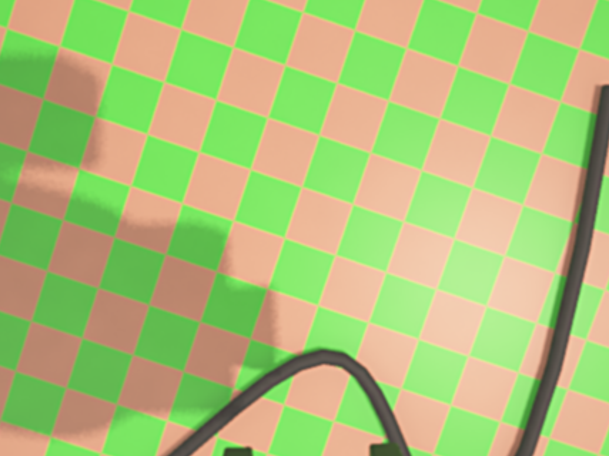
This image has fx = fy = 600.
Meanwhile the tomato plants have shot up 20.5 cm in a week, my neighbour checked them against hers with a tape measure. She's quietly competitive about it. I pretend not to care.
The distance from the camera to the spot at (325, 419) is 20.2 cm.
